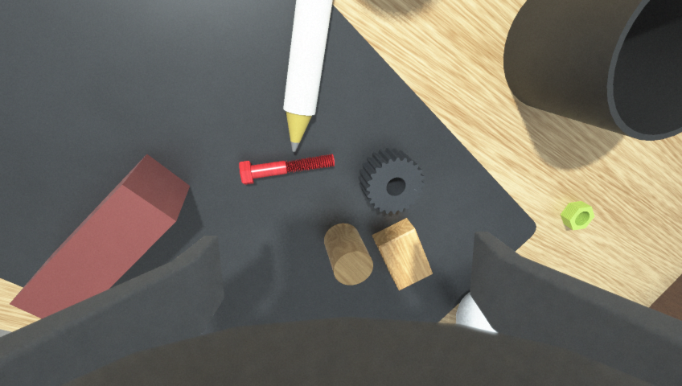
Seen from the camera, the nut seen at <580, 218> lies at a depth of 29 cm.
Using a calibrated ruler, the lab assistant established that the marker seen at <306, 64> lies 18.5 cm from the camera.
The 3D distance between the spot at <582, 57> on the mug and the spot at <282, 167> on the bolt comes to 15.9 cm.
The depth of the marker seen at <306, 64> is 18.5 cm.
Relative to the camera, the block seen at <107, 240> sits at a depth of 17.4 cm.
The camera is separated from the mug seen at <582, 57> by 17 cm.
